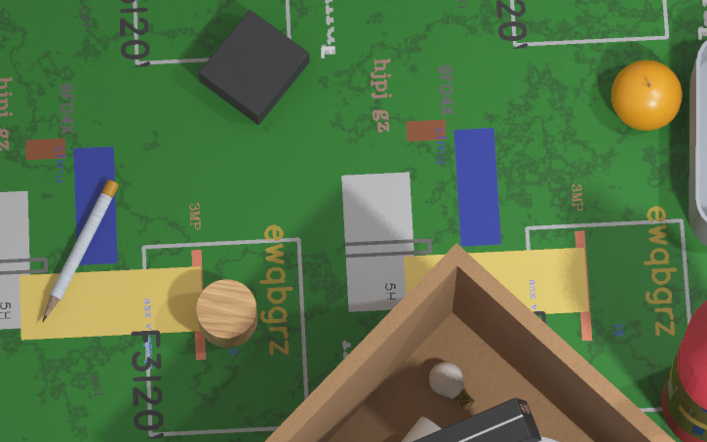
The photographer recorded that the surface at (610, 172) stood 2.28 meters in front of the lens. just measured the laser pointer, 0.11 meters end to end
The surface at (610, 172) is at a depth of 2.28 meters.
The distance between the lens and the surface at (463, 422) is 2.12 meters.
